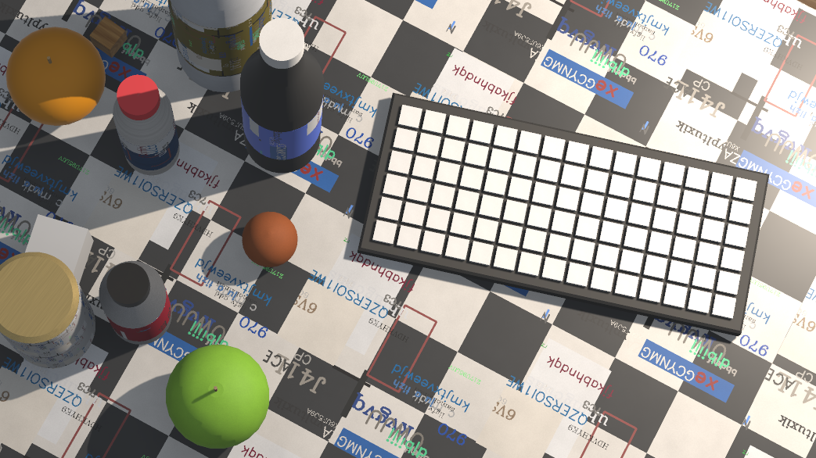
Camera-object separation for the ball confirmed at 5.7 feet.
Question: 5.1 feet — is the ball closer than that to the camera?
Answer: no

